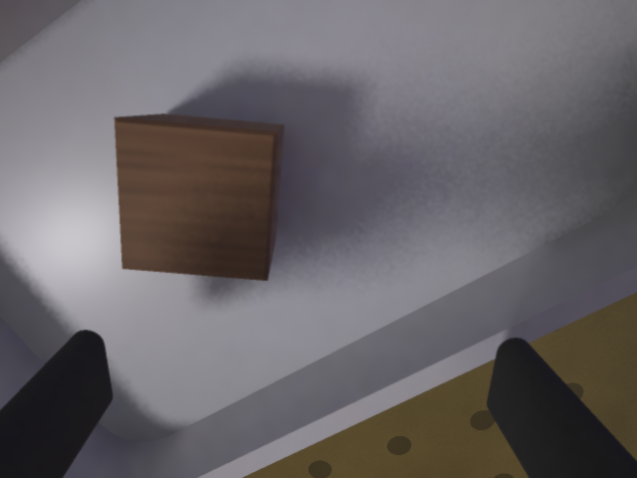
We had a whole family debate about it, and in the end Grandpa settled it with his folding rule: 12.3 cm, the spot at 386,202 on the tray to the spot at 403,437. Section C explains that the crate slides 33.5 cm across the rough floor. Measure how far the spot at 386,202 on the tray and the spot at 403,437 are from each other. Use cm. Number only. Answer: 12.3
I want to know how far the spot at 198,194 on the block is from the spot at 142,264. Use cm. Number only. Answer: 2.9
